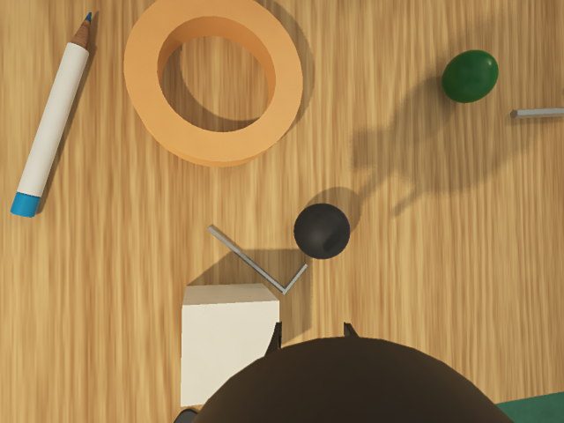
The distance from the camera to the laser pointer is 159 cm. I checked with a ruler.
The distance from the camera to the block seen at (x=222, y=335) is 18 cm.
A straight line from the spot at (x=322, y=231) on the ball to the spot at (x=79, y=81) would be 18 cm long.
